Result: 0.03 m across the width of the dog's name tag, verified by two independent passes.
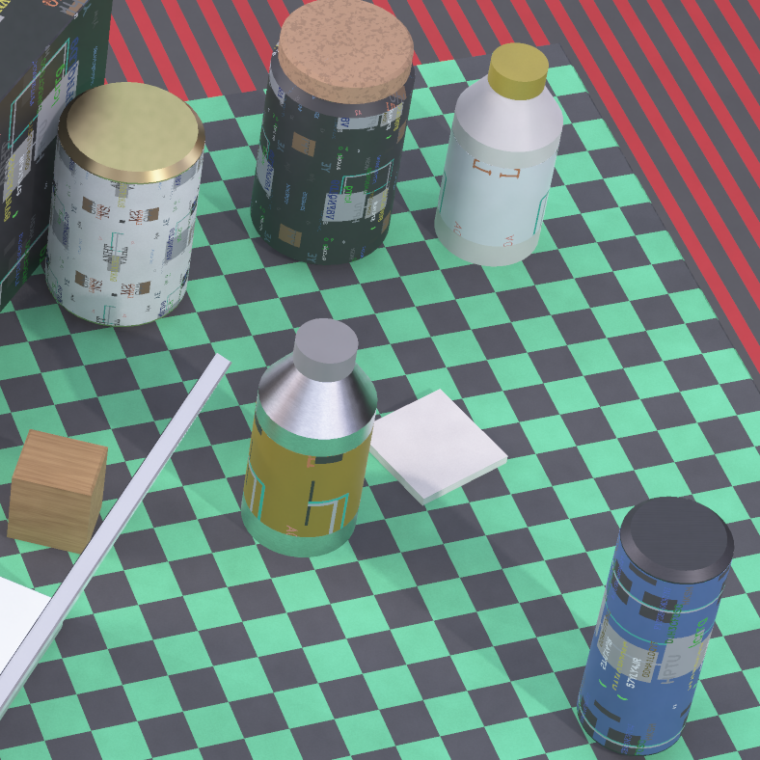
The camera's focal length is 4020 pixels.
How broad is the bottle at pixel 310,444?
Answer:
Width-wise, the bottle at pixel 310,444 comes in at 0.06 m.
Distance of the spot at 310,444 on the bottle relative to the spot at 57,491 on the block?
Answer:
The distance from the spot at 57,491 on the block to the spot at 310,444 on the bottle is 0.12 m.
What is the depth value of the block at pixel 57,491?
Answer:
In camera coordinates, the block at pixel 57,491 has a depth of 1.93 m.
